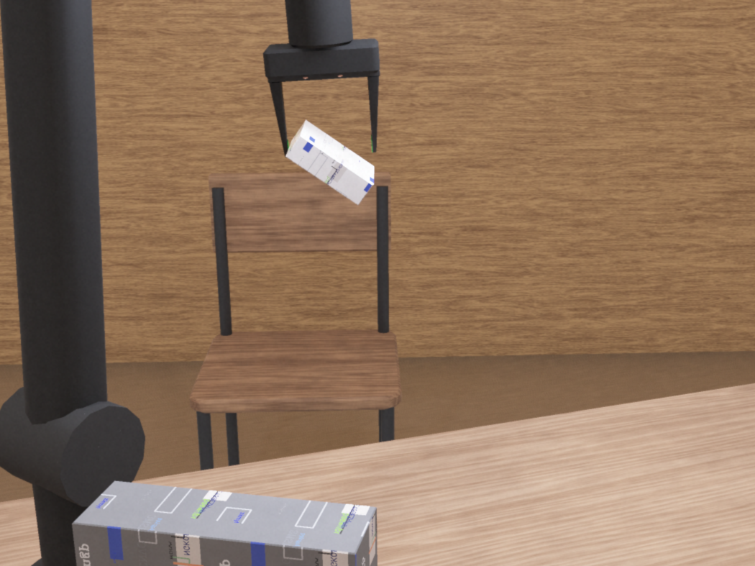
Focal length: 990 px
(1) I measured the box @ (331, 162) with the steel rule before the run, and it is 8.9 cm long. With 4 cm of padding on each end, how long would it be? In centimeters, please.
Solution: 16.9 cm
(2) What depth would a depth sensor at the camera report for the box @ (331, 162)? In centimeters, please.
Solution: ~97.7 cm
